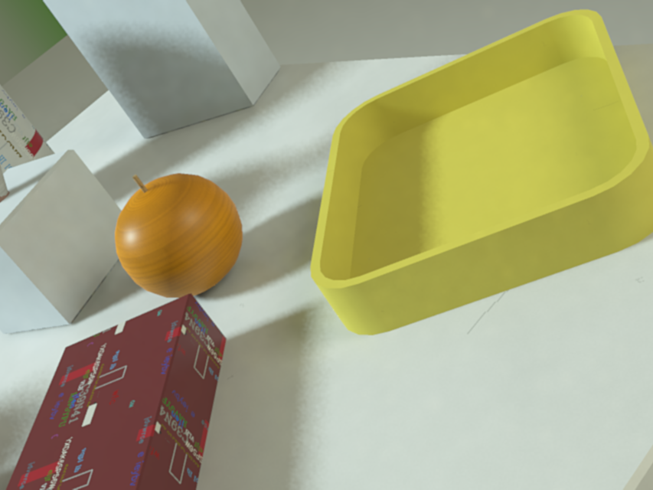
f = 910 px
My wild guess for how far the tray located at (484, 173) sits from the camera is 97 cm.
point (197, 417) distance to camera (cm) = 39
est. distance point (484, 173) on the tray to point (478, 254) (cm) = 9
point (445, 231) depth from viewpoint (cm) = 41
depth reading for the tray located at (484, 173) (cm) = 44
